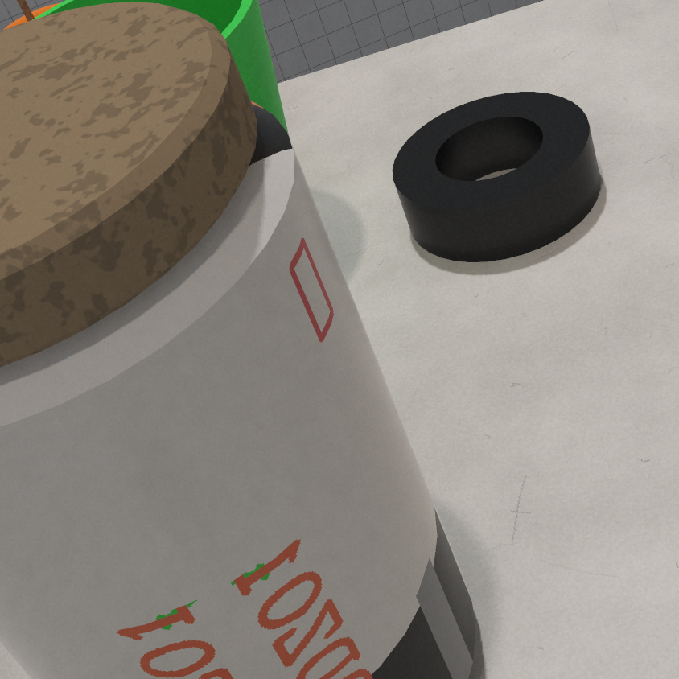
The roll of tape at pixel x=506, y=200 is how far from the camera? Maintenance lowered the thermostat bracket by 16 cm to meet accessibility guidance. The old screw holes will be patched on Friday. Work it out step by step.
Physical span ≈ 5.6 cm
Edges: (402, 205), (593, 150)
Apparent span = √((593 − 402)² + (205 − 150)²) = 199 px
Focal length ≈ 1190 px
Depth = focal length × physical span ÷ apparent span = 1190 × 5.6 ÷ 199 = 33.5 cm
